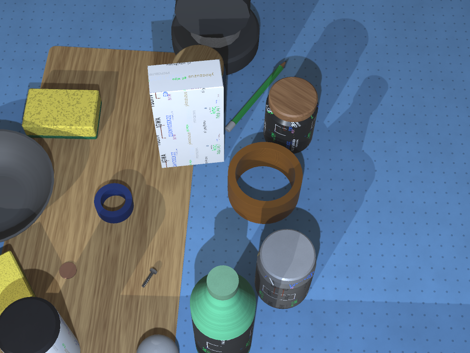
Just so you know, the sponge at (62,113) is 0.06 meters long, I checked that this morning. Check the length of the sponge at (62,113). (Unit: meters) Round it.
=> 0.06 meters
